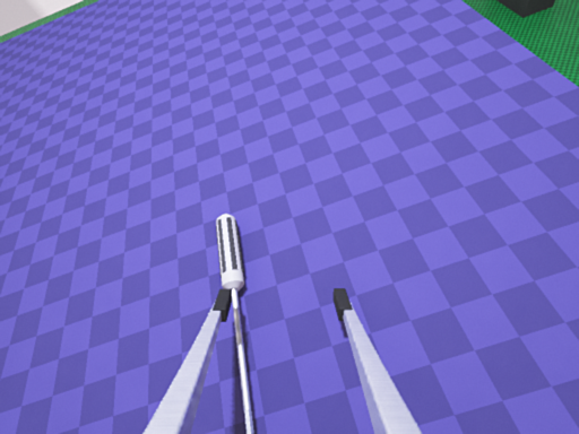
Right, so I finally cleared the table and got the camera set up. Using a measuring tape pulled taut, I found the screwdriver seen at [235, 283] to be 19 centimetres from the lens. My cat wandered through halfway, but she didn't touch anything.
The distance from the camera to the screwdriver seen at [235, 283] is 19 centimetres.
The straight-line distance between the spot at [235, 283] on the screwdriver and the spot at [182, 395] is 9 centimetres.
